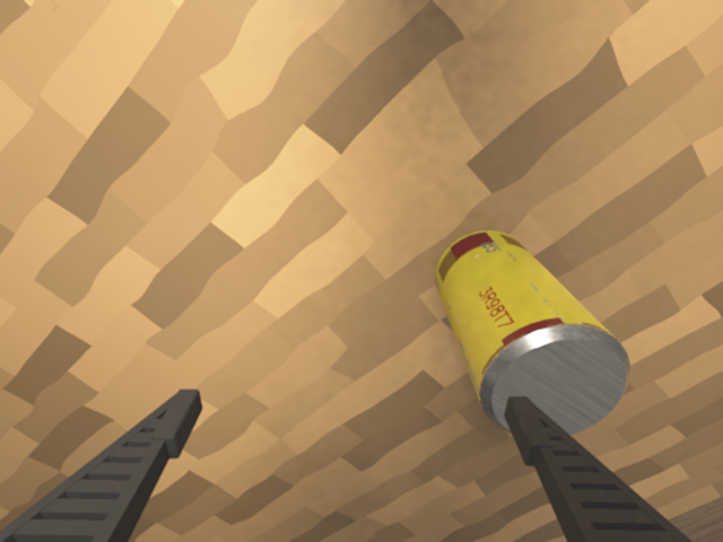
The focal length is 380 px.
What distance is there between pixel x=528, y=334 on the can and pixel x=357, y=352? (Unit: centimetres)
approx. 17.1 cm
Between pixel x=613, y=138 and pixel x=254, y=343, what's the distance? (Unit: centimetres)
approx. 28.8 cm
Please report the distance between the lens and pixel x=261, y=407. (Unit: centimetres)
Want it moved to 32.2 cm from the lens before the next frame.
approx. 33.5 cm
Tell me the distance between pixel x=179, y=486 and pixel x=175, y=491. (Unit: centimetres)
approx. 1 cm
